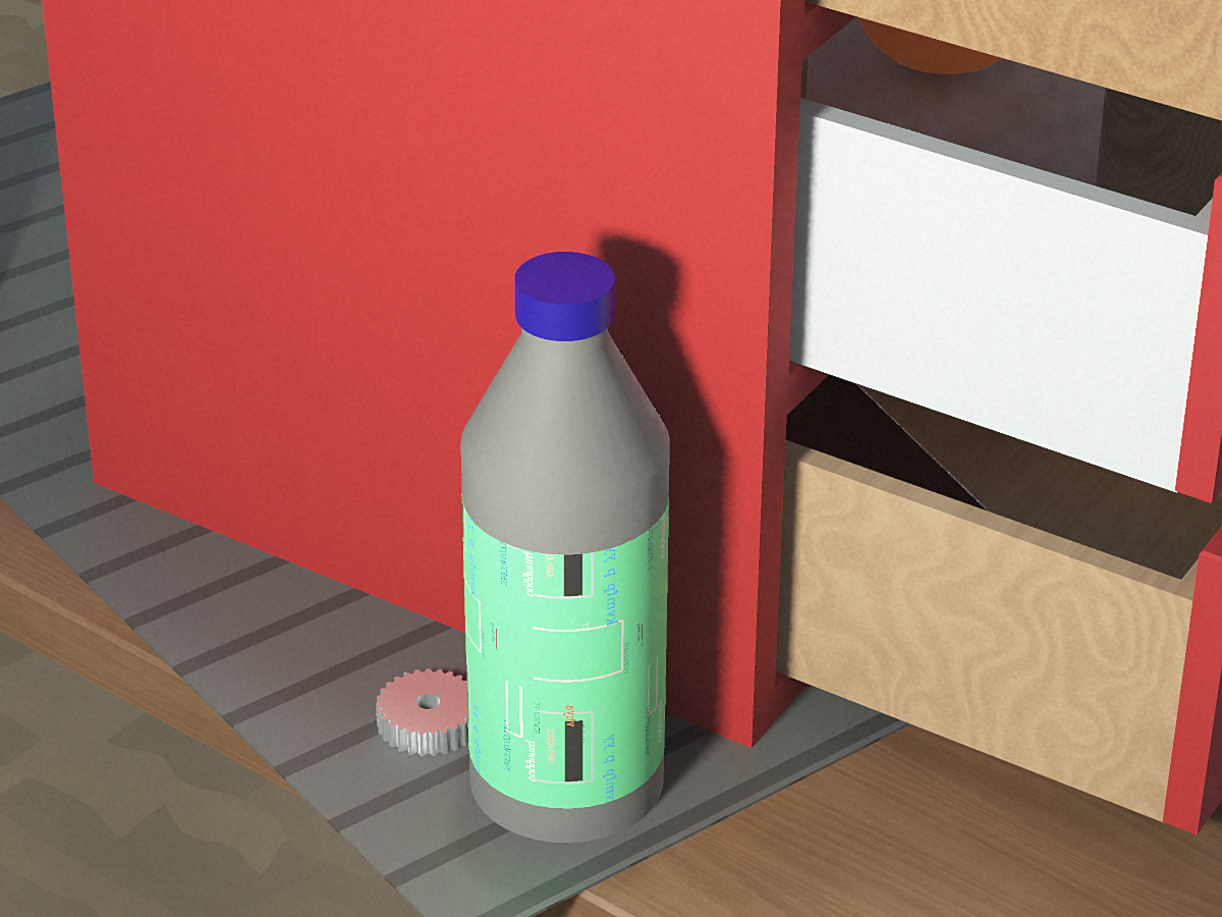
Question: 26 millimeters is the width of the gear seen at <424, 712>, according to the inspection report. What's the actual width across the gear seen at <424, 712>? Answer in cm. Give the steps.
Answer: Actual size = 2.6 cm, as given
So the width is 2.6 cm.
